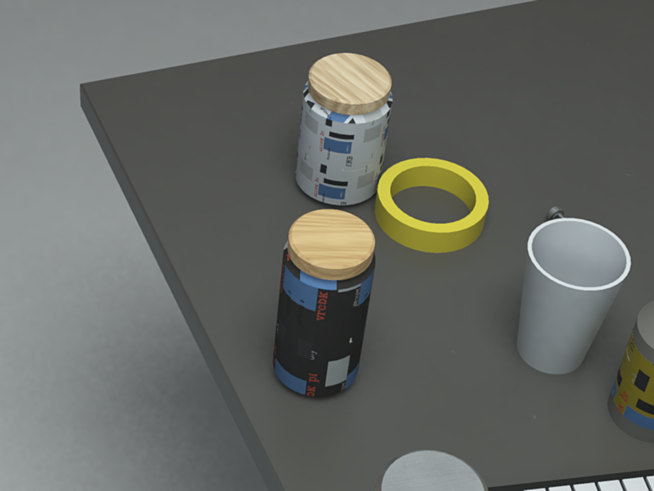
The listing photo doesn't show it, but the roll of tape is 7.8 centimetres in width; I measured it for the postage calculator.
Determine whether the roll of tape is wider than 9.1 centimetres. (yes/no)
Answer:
no
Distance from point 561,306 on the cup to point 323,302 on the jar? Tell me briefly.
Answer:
It comes to 15.2 centimetres.
